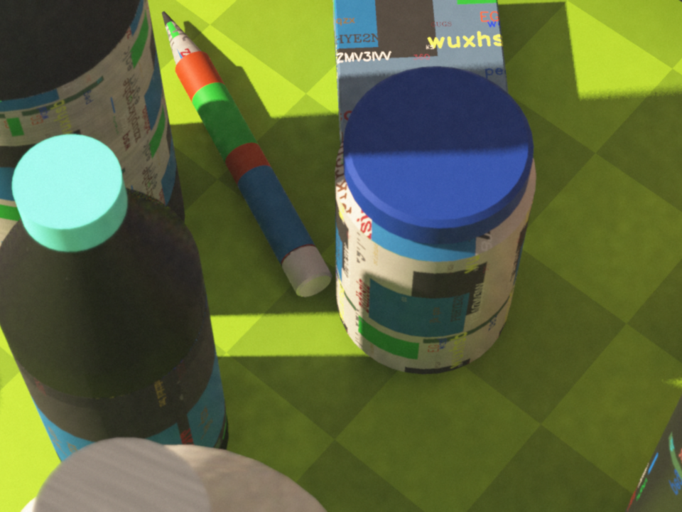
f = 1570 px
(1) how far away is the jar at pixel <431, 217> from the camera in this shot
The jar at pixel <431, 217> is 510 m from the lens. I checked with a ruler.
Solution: I think there's been a mix-up: it looks like 506 millimetres, not 510 m.
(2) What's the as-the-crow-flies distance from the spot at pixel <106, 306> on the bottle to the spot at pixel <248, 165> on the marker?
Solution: 191 millimetres
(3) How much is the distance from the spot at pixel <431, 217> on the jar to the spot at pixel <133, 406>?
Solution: 112 millimetres
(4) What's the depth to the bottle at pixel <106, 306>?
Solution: 454 millimetres
